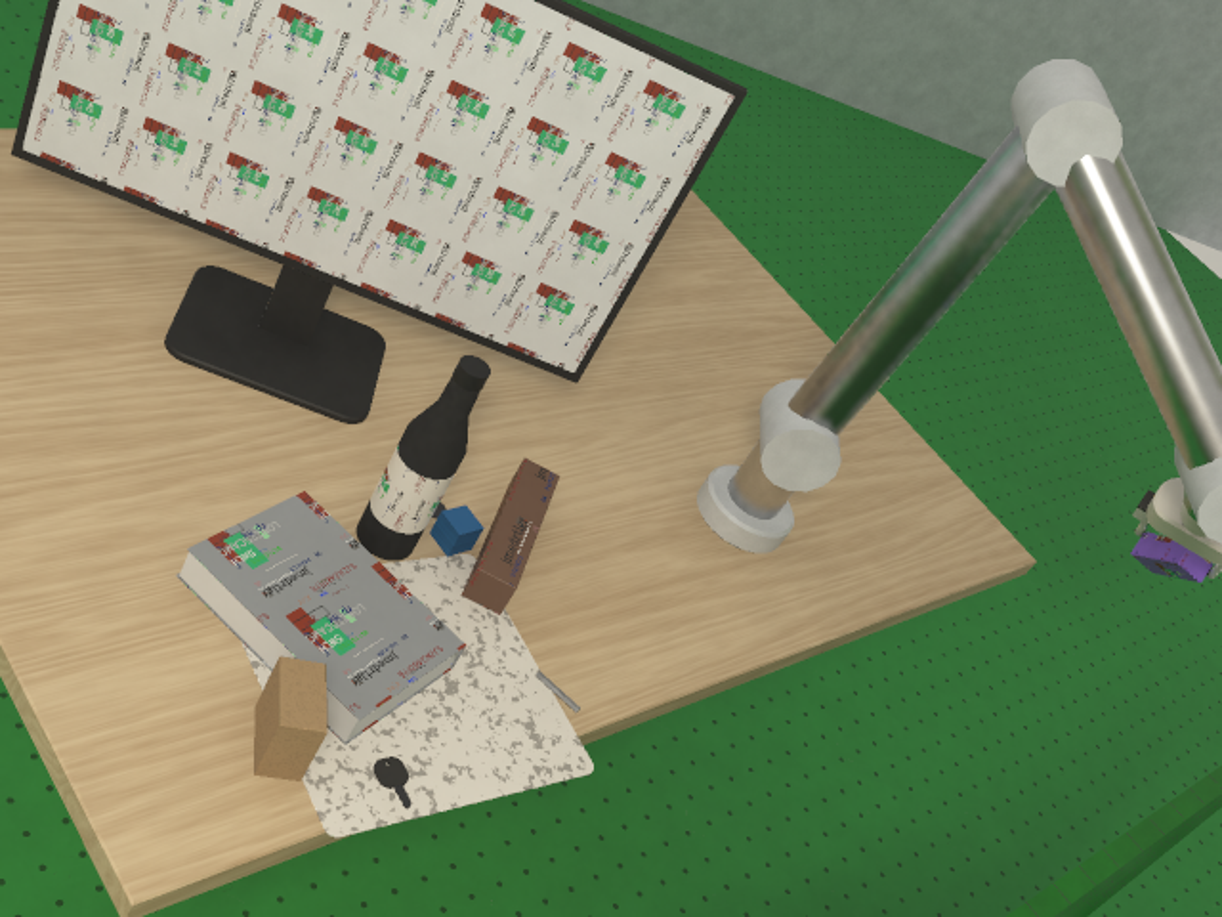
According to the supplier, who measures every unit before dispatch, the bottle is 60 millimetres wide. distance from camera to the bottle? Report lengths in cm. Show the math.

Real size ~ 6.0 cm (your figure)
Opposite edges: (399, 442), (456, 472)
Size in pixels = sqrt((456 - 399)**2 + (472 - 442)**2) = 64 px
Focal length ~ 1450 px
Distance = focal length * real size / size in pixels = 1450 * 6.0 / 64 = 135.9 cm
